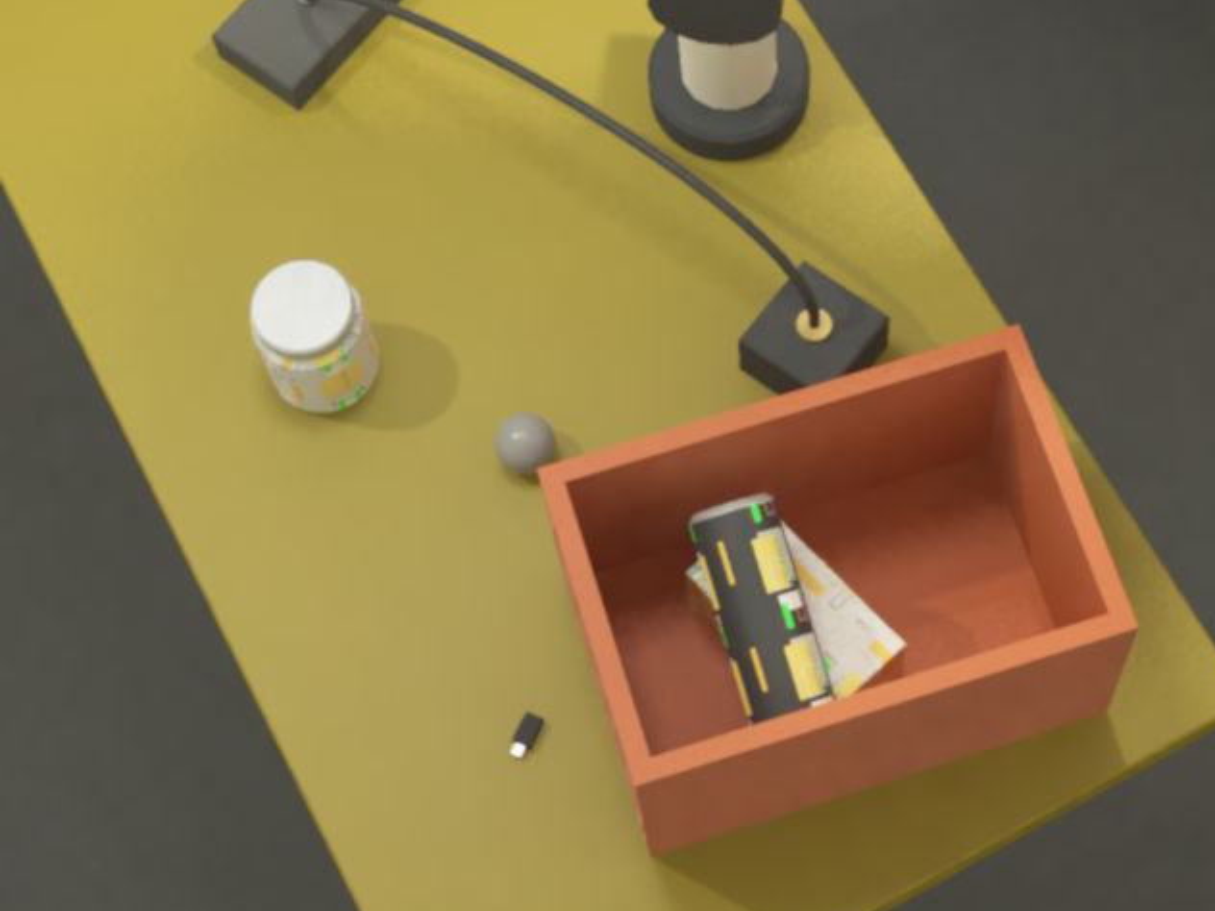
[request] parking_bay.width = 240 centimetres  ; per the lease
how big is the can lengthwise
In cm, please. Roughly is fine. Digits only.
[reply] 13
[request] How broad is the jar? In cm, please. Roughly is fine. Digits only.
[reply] 7
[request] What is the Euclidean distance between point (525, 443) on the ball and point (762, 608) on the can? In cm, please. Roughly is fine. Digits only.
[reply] 24
